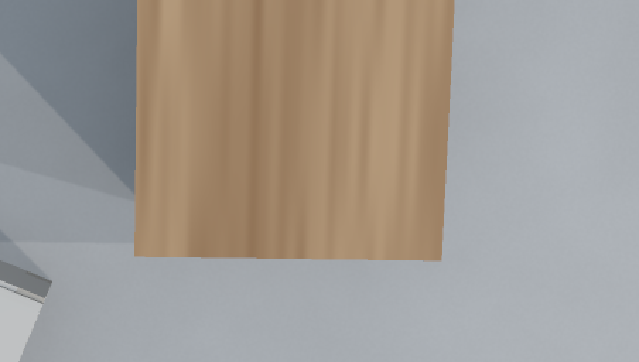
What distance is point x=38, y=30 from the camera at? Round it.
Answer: ~24 centimeters.
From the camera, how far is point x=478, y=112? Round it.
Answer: ~25 centimeters.
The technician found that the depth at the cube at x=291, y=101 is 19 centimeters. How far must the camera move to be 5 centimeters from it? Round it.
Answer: 14 centimeters.
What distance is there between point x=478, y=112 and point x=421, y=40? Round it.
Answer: ~6 centimeters.
